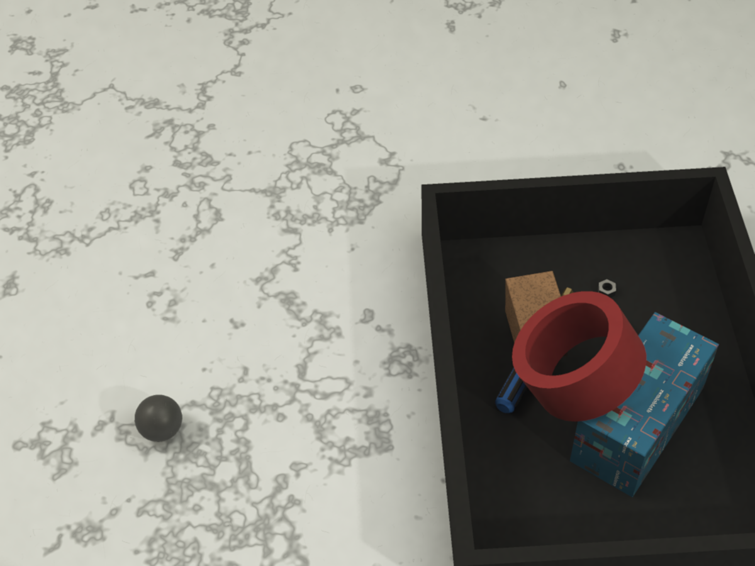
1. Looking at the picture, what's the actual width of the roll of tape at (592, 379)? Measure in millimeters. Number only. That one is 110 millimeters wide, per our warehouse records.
110
